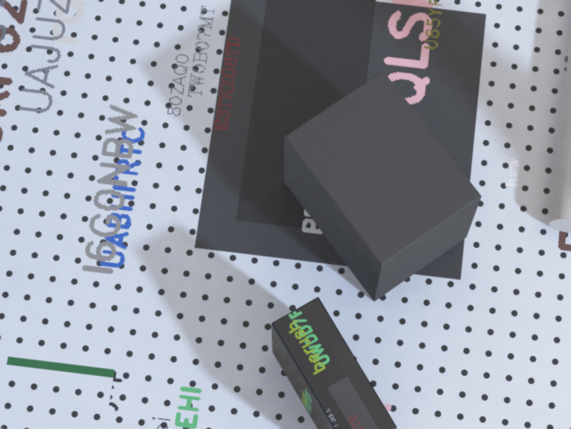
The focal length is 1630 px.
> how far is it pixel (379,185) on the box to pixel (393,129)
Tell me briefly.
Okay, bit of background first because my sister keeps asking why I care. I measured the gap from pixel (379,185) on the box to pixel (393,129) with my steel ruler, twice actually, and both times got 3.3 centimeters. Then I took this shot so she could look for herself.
3.3 centimeters
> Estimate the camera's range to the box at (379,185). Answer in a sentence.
The camera is 87.2 centimeters from the box at (379,185).
